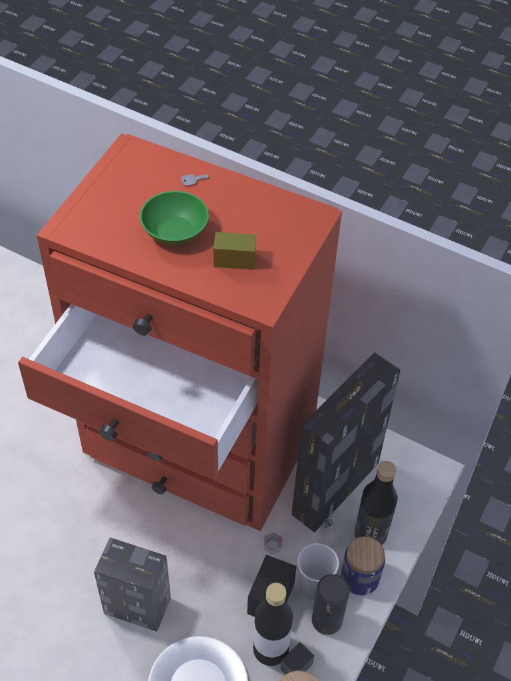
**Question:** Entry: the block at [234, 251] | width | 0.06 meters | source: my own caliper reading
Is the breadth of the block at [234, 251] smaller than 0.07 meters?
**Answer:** yes

